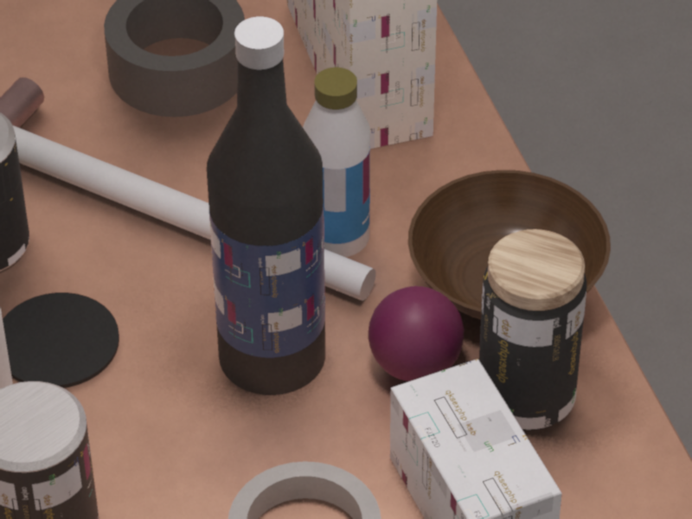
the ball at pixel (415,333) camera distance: 5.4 feet
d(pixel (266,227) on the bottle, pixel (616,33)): 5.1 feet
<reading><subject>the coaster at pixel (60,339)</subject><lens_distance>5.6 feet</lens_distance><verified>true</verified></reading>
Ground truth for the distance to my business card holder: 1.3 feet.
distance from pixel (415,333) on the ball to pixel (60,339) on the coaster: 0.9 feet
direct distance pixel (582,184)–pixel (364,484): 4.3 feet
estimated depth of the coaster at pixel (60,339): 5.6 feet
